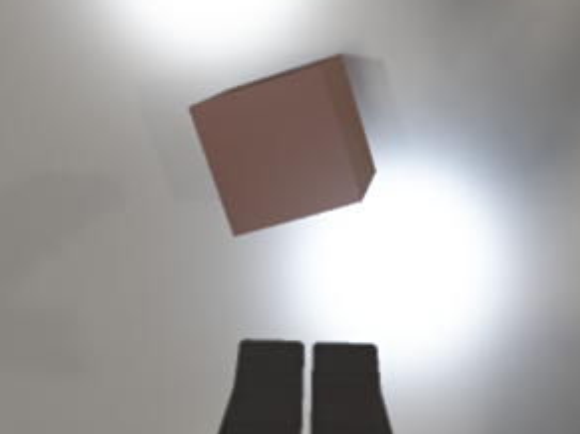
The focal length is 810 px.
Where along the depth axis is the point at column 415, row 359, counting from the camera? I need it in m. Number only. 0.22
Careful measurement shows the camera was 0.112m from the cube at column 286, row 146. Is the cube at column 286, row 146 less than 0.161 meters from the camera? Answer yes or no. yes
